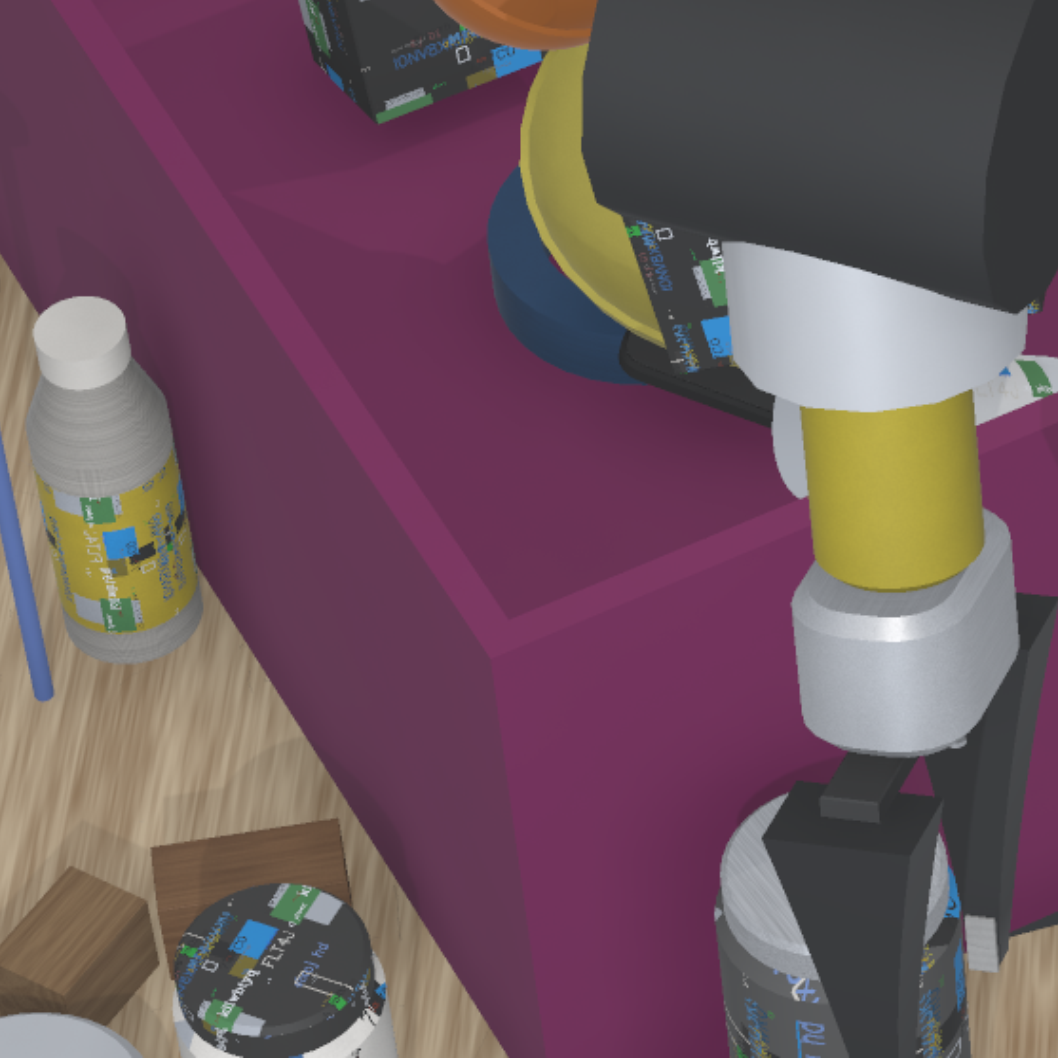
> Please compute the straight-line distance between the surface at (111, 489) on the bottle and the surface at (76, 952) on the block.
About 0.16 m.
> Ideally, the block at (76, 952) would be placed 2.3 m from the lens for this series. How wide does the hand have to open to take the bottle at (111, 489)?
About 0.05 m.
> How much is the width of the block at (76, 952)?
About 0.05 m.
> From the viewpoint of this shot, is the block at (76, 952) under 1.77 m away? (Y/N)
N.
